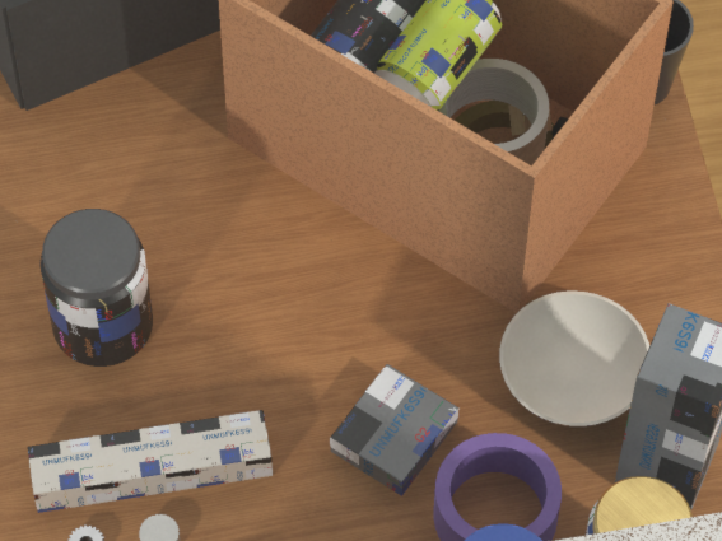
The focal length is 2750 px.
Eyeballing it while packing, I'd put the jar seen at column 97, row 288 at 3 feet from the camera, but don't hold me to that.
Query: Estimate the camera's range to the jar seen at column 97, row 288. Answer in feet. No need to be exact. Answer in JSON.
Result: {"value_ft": 7}
